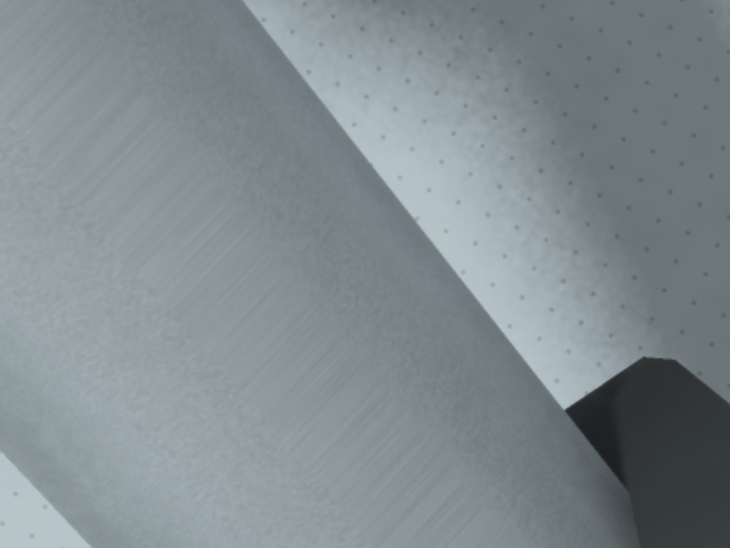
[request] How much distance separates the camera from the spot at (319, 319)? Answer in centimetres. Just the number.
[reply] 46.1
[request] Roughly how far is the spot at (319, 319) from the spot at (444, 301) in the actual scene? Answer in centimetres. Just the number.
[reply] 3.2
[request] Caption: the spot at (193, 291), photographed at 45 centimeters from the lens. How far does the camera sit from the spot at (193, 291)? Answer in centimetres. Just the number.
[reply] 45
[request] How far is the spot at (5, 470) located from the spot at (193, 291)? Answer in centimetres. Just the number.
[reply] 49.7
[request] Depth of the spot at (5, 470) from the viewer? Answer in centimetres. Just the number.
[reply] 93.7
